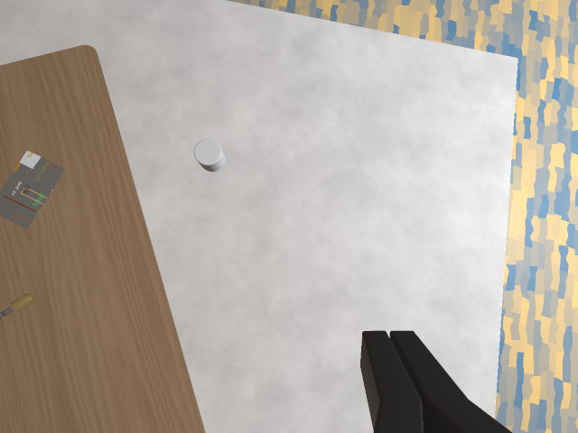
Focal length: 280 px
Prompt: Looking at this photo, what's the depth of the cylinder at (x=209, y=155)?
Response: Somewhere near 341 mm.

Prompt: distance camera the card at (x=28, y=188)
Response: 351 mm from the camera.

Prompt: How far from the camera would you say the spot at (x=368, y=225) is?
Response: About 372 mm.

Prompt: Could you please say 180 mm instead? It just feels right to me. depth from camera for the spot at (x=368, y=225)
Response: Looks like 372 mm.

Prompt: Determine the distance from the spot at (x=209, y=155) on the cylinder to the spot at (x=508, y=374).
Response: ~1317 mm

